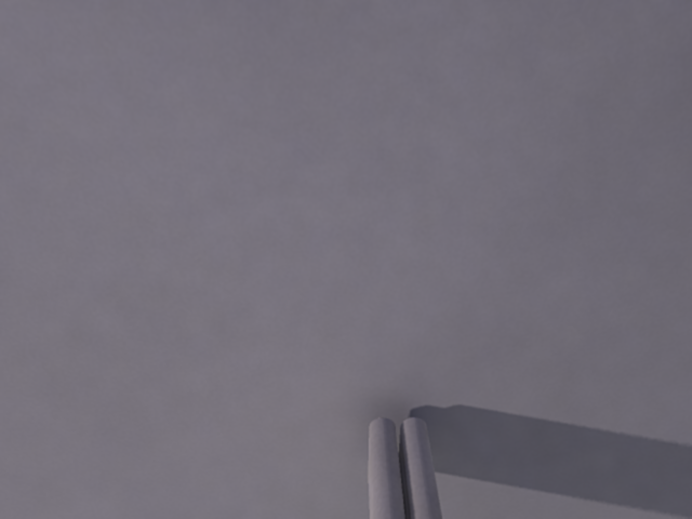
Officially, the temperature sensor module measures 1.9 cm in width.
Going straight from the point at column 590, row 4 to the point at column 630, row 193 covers 3.2 cm.
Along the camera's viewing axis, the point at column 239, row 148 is 8.2 cm out.
